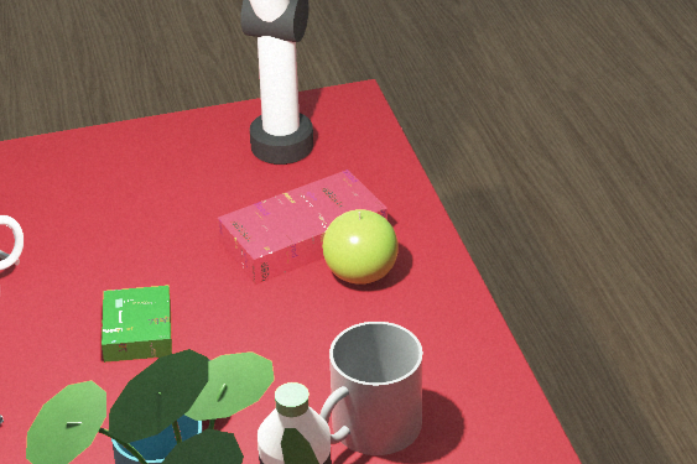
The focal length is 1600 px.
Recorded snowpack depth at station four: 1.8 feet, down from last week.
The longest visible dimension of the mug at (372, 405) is 0.4 feet.
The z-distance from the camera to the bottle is 4.6 feet.
